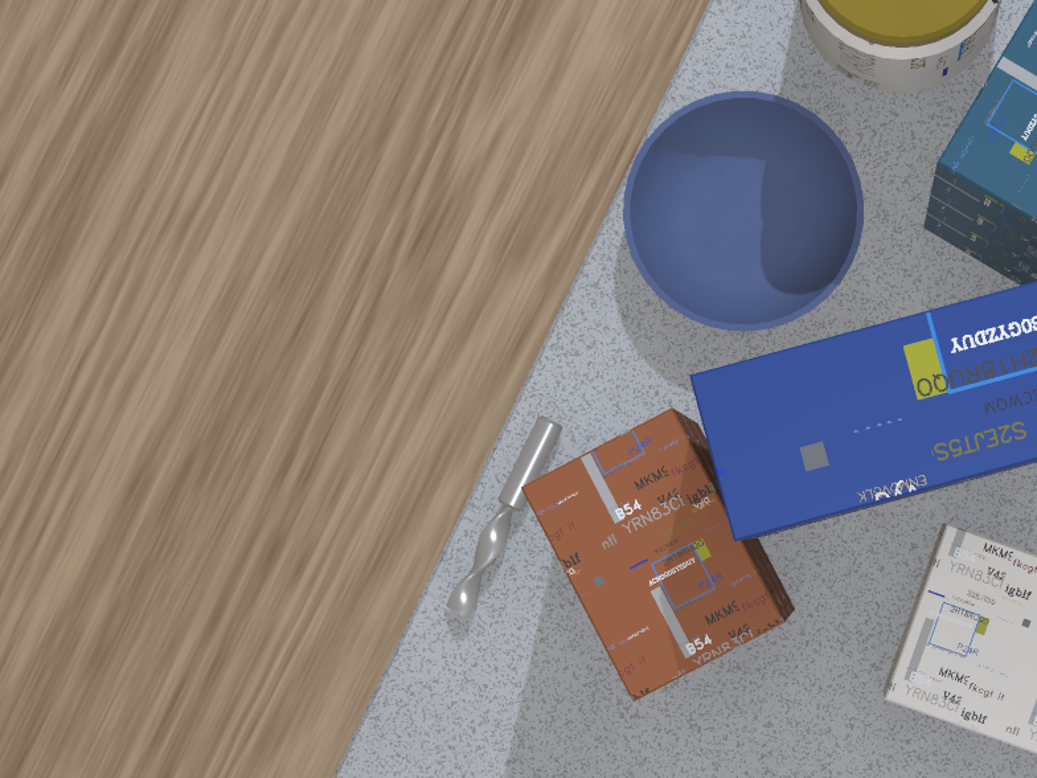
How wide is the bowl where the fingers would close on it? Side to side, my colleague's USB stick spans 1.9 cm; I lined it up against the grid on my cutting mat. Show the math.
Depth ≈ 115.3 cm
Edge pixels: (623, 211), (863, 211)
Size in pixels = 863 − 623 = 240 px
Focal length ≈ 2700 px
Actual size = depth × size in pixels ÷ focal length = 115.3 × 240 ÷ 2700 = 10.2 cm
